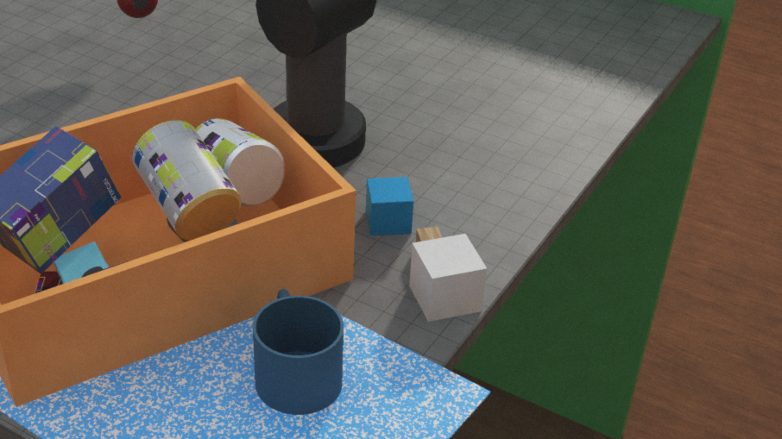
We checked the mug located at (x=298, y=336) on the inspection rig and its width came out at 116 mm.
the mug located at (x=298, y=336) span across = 116 mm
